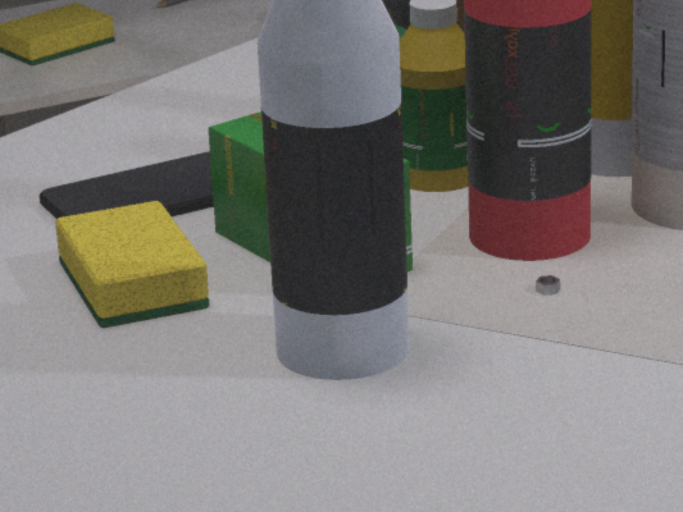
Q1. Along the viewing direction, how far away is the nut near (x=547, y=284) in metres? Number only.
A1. 1.42

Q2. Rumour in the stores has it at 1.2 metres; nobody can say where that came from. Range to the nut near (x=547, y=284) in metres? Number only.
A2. 1.42

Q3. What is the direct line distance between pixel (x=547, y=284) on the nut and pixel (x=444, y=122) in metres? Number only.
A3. 0.18

